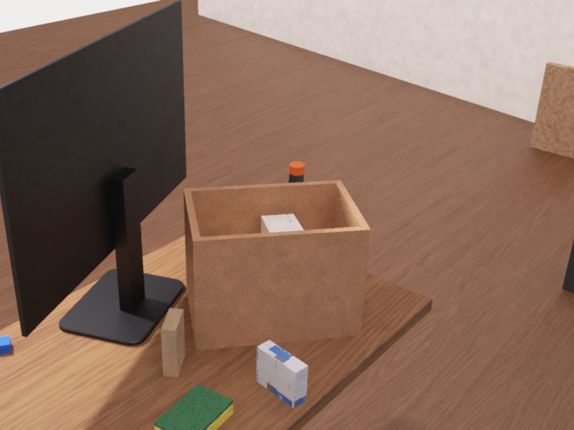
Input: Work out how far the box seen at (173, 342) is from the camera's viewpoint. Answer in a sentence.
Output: The box seen at (173, 342) is at a depth of 48.9 inches.
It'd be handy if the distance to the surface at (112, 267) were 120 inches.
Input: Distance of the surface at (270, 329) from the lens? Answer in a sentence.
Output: The depth of the surface at (270, 329) is 53.2 inches.
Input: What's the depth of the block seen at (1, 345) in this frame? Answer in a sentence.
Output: The depth at the block seen at (1, 345) is 51.4 inches.
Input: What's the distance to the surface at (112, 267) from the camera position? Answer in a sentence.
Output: Relative to the camera, the surface at (112, 267) sits at a depth of 115.5 inches.
